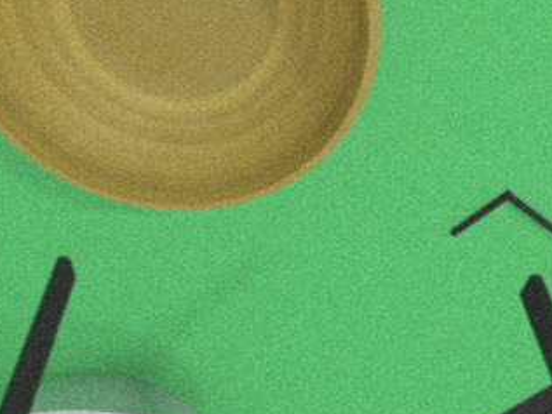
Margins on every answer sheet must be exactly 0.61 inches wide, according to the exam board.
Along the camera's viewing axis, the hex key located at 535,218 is 9.2 inches out.
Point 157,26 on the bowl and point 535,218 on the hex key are 6.6 inches apart.
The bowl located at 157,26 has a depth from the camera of 6.9 inches.
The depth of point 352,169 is 8.7 inches.
